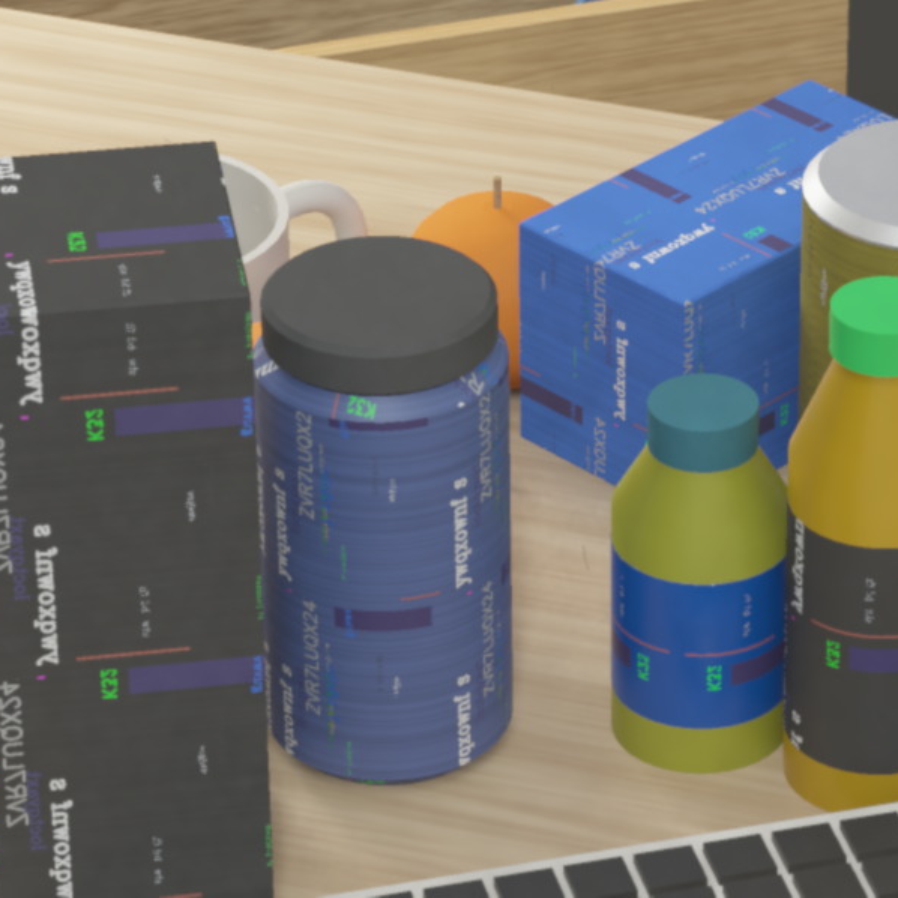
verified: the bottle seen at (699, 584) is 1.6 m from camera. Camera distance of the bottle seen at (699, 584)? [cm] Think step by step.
Distance = 160.0 cm (your figure)
There's nothing to calculate: the depth is 160.0 cm.
